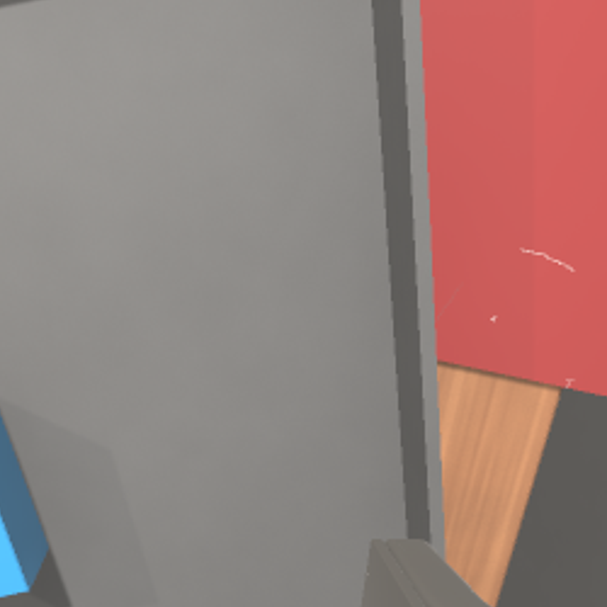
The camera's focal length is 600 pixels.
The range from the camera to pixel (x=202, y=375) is 19.2cm.
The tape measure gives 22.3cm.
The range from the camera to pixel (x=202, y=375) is 22.3cm.
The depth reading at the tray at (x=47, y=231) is 20.7cm.
